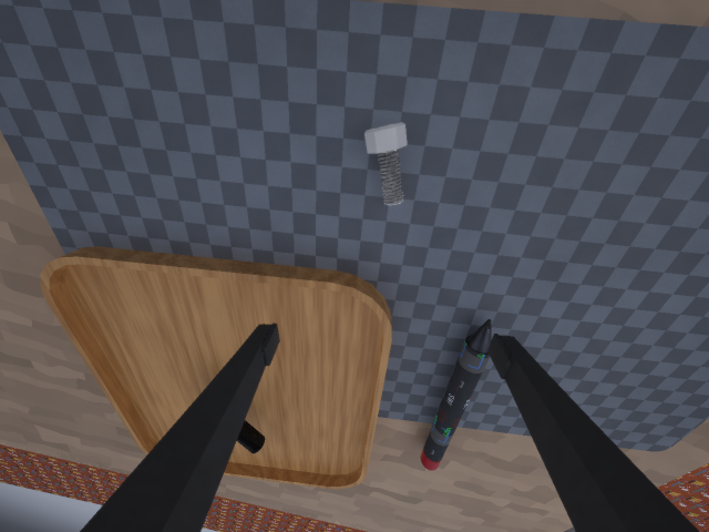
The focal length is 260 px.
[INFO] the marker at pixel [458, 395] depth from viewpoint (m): 0.147
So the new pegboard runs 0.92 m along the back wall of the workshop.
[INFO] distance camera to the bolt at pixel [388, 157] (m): 0.094
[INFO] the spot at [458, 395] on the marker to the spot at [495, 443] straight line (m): 0.085
